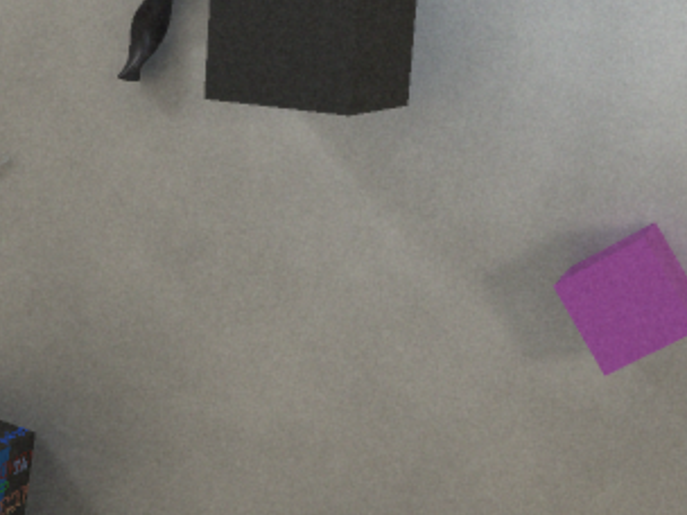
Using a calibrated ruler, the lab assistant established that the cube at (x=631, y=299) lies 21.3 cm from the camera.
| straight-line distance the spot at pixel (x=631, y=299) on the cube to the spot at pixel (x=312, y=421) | 8.4 cm. |
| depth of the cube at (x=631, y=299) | 21.3 cm. |
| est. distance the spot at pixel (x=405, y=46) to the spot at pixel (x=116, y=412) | 11.5 cm. |
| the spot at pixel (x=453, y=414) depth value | 25.1 cm. |
